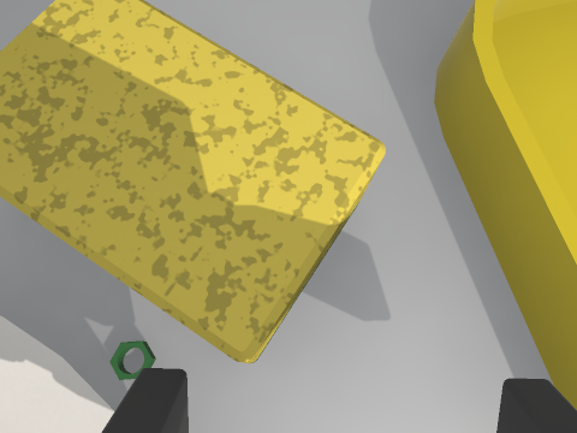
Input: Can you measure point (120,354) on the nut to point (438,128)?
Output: 0.121m
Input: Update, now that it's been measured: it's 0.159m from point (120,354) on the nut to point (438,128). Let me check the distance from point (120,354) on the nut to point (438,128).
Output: 0.159m
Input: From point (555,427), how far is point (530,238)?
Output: 0.076m
